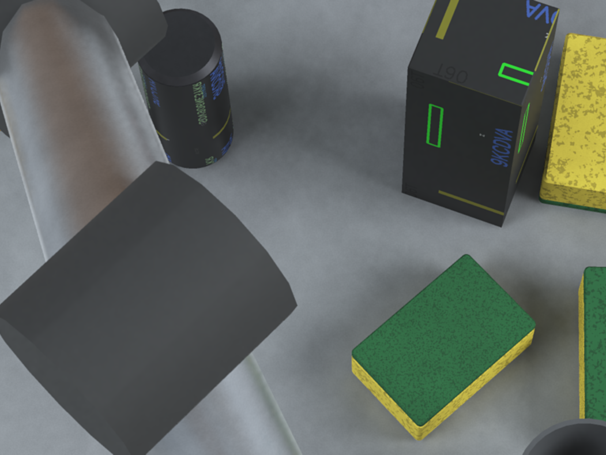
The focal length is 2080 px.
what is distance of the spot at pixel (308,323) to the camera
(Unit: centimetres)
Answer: About 134.5 cm.
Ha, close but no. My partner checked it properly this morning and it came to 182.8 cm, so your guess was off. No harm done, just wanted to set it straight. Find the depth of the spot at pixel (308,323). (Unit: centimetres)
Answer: The answer is 182.8 cm.
